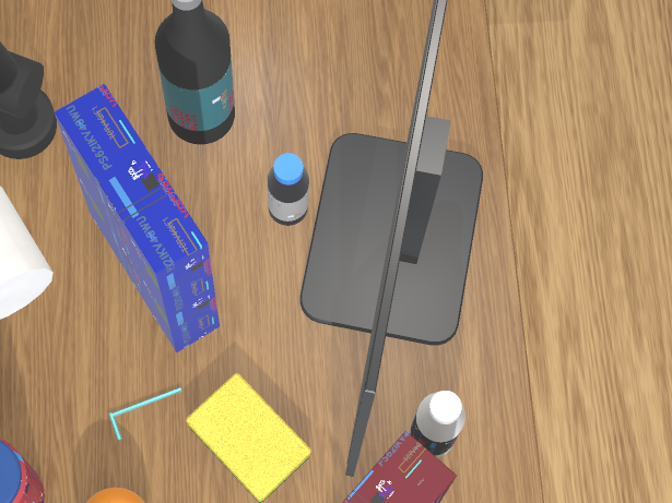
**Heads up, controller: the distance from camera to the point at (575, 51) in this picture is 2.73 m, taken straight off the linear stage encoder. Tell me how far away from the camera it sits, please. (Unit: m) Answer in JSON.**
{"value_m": 2.73}

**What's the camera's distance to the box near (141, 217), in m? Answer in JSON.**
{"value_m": 1.36}

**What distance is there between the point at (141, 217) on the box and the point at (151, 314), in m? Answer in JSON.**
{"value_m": 0.29}

